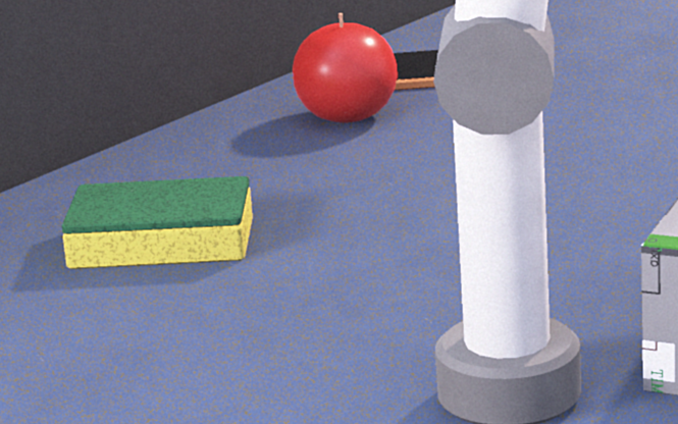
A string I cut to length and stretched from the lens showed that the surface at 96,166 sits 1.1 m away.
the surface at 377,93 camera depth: 1.12 m
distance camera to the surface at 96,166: 1.1 m
